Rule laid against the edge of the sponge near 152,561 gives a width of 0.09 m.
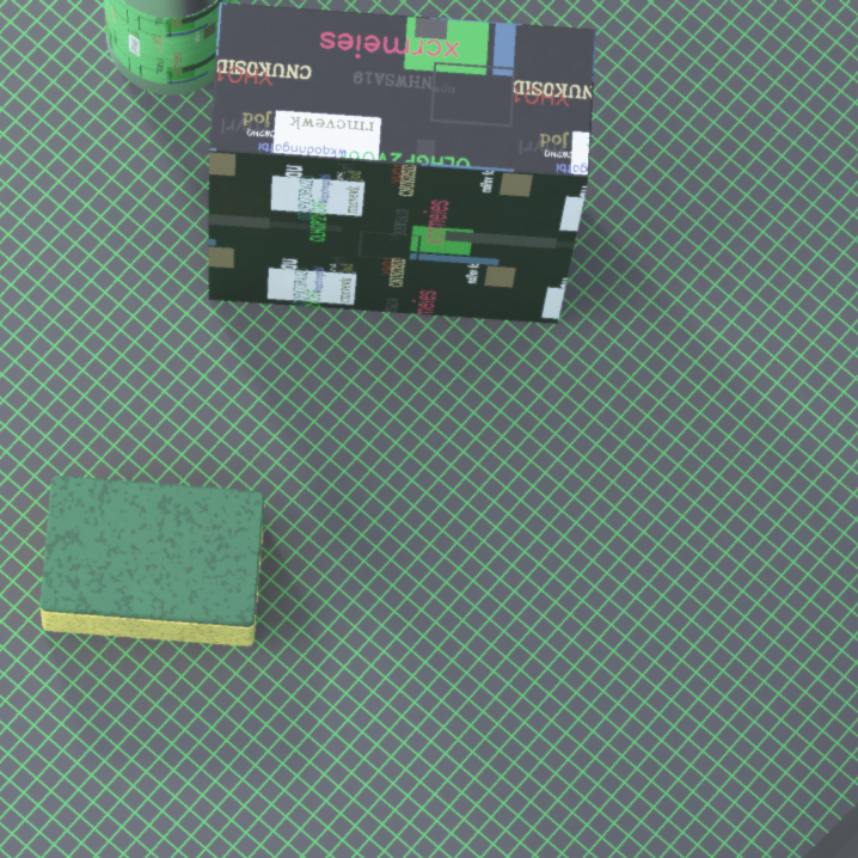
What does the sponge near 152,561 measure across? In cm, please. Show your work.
Physical size ≈ 9.0 cm (as stated)
No estimate is needed, so the answer is 9.0 cm.
